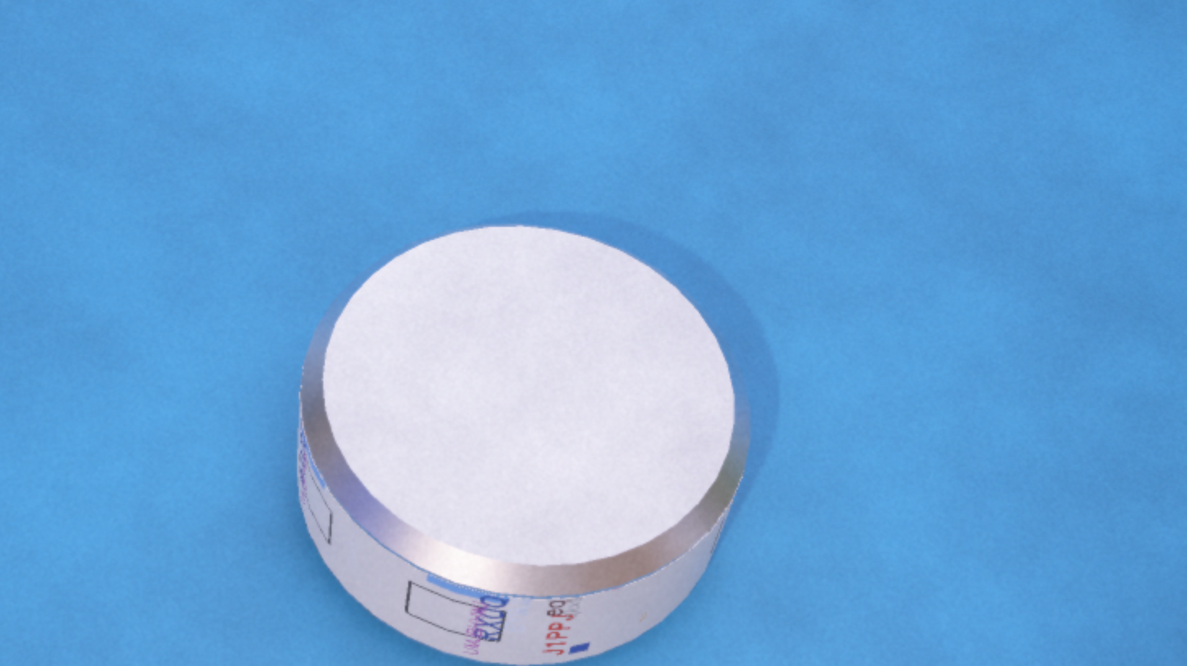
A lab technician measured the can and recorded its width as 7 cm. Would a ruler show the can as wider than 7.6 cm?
No

